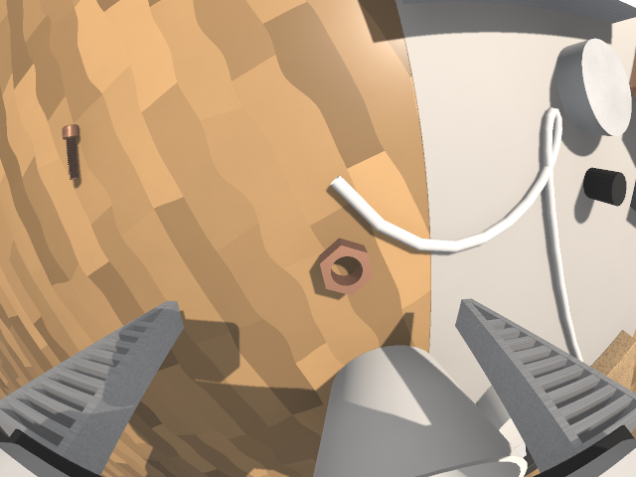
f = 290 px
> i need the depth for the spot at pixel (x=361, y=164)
11.1 cm.
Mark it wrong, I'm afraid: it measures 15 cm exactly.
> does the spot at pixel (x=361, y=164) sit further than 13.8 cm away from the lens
Yes.
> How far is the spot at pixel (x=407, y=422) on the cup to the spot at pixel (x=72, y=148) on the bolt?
24.8 cm.
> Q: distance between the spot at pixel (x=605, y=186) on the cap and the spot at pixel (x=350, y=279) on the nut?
19.4 cm.
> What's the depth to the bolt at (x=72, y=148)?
13.5 cm.
